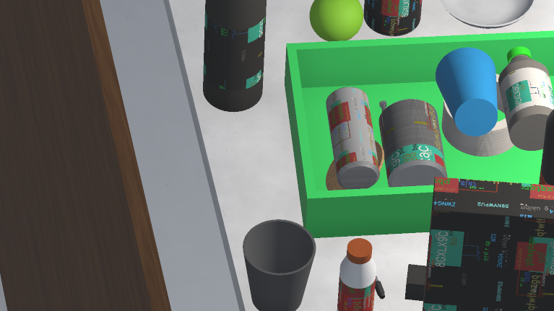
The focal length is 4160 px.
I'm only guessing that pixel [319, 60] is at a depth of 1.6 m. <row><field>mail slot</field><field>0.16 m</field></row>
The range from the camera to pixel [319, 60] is 5.25 m.
